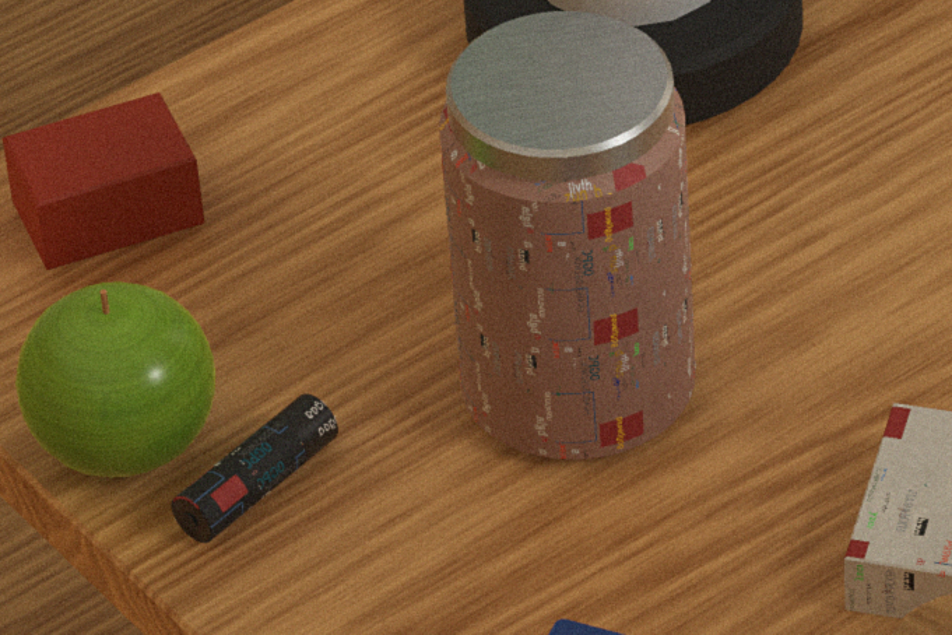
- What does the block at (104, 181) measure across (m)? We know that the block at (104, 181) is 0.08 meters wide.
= 0.08
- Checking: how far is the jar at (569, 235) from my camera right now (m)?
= 1.97
